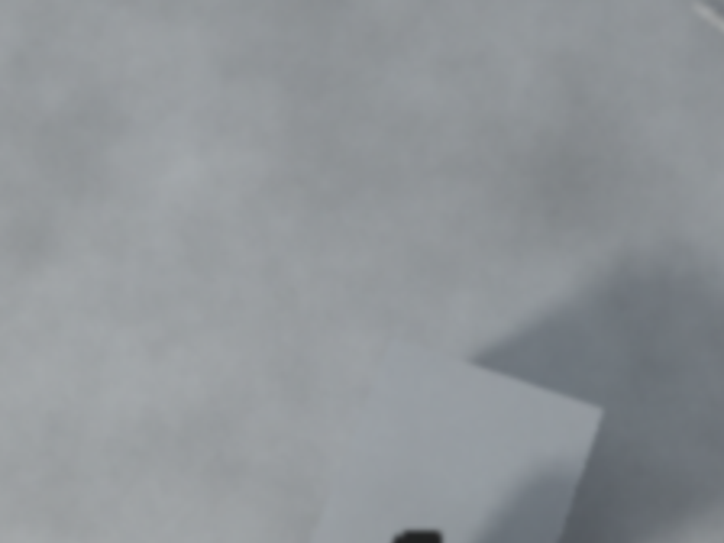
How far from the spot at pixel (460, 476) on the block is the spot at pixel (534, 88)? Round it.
I'd say 13 centimetres.
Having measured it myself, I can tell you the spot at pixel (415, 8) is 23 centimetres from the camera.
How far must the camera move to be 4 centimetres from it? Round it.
That comes to 19 centimetres.
